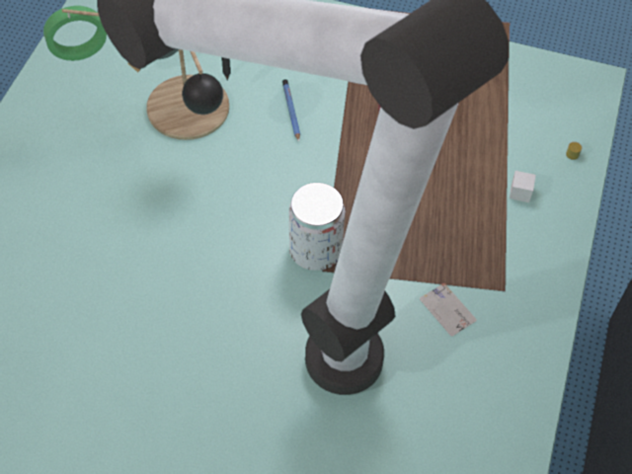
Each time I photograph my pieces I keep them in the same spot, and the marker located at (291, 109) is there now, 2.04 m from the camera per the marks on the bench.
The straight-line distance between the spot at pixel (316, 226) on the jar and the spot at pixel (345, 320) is 0.24 m.
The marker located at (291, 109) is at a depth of 2.04 m.
